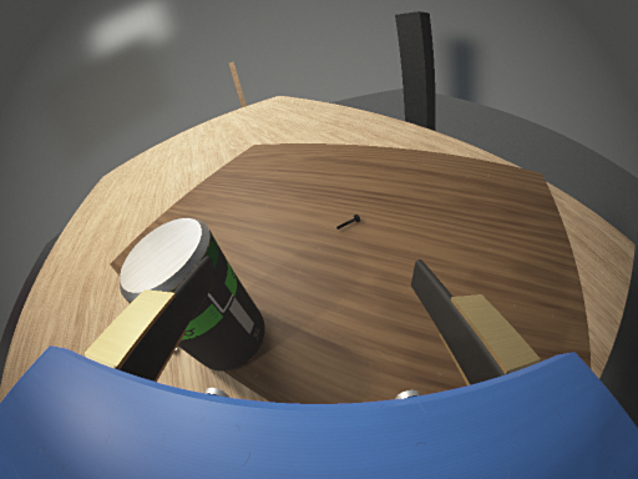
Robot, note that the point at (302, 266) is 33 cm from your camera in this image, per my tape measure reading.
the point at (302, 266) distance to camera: 33 cm
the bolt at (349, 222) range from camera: 37 cm
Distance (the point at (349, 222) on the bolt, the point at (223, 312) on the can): 23 cm
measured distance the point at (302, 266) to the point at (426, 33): 204 cm
